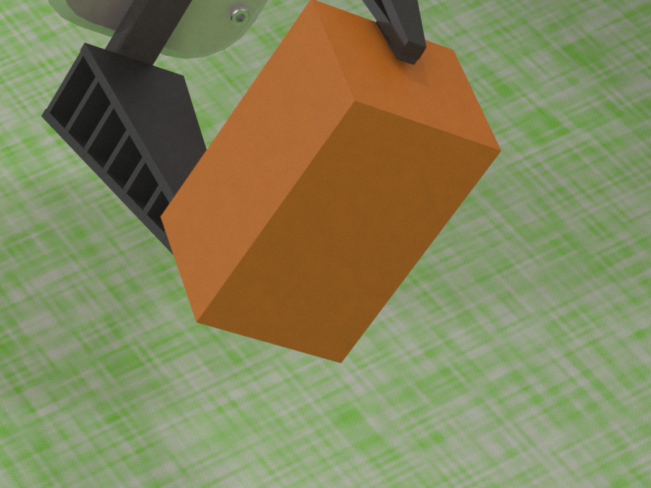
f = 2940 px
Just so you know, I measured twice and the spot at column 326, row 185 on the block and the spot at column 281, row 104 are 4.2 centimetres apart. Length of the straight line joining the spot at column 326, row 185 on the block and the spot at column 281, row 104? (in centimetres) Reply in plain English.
I'll go with the given 4.2 centimetres.
